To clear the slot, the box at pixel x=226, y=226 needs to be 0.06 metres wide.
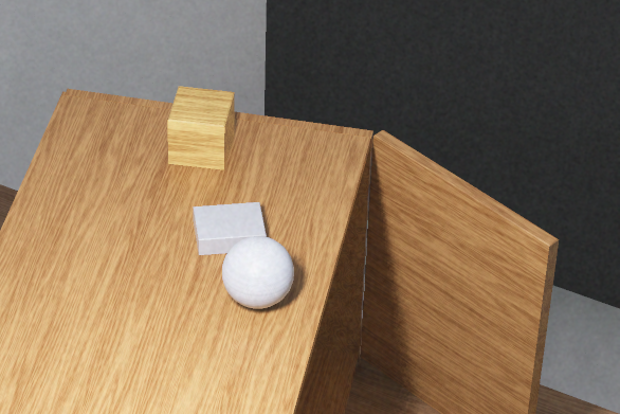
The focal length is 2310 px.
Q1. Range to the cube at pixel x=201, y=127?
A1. 2.25 metres.

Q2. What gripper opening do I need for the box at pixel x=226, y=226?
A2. 0.07 metres.

